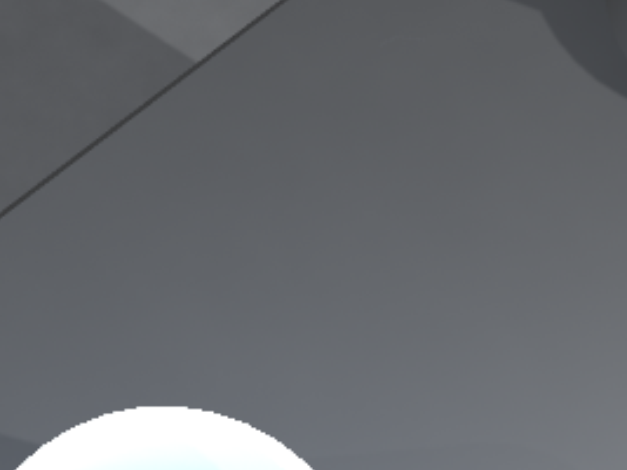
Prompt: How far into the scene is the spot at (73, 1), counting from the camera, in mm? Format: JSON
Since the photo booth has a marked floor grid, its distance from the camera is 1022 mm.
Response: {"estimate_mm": 1022}

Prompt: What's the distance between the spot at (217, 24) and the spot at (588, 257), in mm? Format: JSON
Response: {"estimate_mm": 752}

